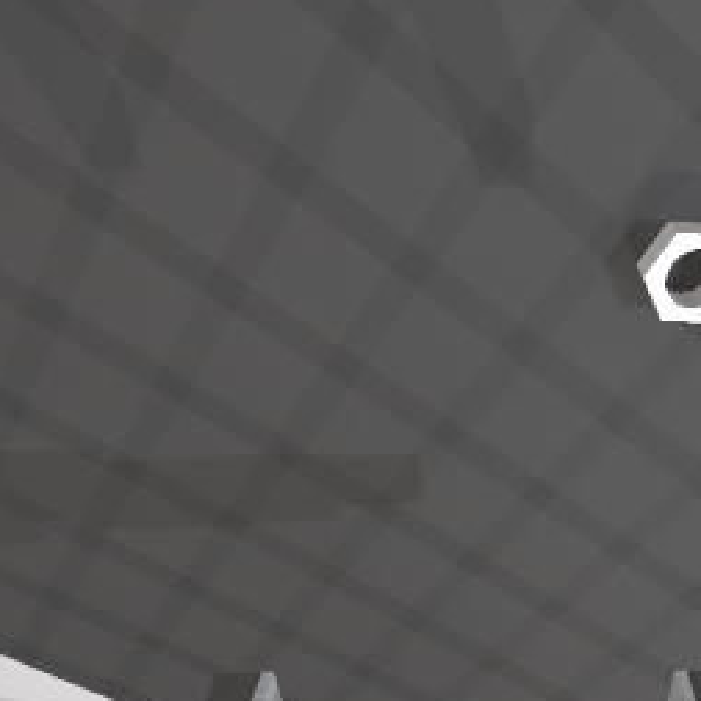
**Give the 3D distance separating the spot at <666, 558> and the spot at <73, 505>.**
17.5cm.

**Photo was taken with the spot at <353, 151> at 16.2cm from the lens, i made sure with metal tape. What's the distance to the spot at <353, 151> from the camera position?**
16.2cm.

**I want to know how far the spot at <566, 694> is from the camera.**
21.6cm.

